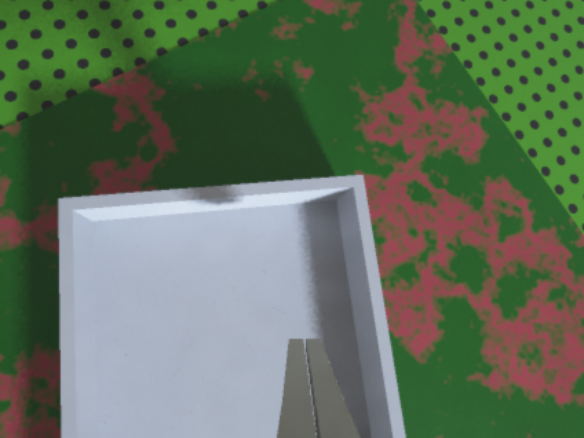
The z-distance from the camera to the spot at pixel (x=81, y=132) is 172 millimetres.
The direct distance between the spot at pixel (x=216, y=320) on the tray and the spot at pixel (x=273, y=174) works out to 67 millimetres.
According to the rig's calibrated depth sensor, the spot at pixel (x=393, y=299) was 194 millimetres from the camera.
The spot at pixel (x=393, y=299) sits 194 millimetres from the camera.
